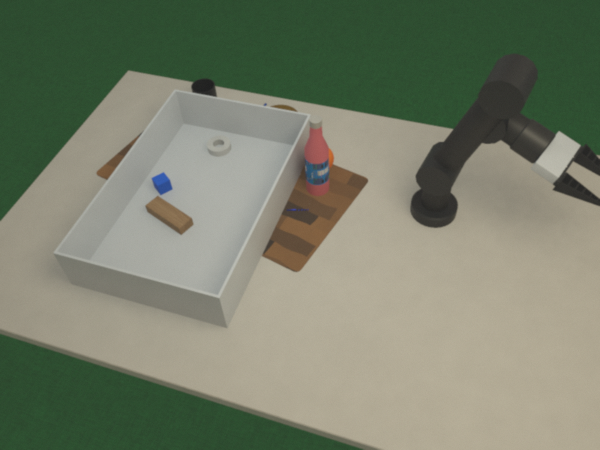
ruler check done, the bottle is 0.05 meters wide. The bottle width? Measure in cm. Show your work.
Actual size = 5.0 cm (given)
No estimate is needed, so the answer is 5.0 cm.
